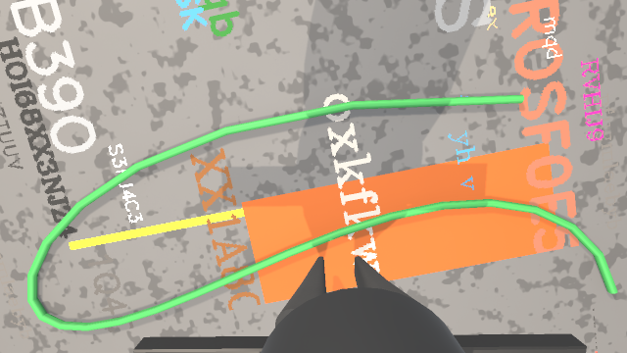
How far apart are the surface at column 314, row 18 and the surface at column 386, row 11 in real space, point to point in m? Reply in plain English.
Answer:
Roughly 0.036 meters in a straight line.
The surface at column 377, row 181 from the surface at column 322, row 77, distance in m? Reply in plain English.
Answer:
The distance is about 0.062 meters.
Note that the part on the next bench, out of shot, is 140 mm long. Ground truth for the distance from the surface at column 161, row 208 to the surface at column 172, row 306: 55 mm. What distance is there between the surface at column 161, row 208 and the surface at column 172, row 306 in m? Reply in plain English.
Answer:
You said it's 0.055 meters.
